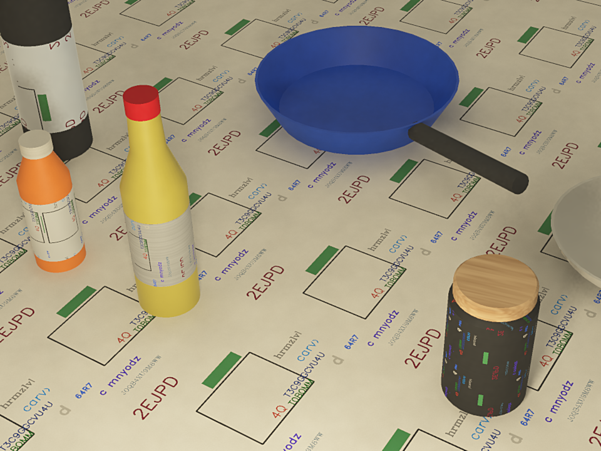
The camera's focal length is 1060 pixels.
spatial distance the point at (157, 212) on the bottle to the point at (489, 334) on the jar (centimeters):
31
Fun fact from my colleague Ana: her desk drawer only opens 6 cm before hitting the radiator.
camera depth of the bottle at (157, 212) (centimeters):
93
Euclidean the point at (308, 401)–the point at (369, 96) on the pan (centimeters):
49
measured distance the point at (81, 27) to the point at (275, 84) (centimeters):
33
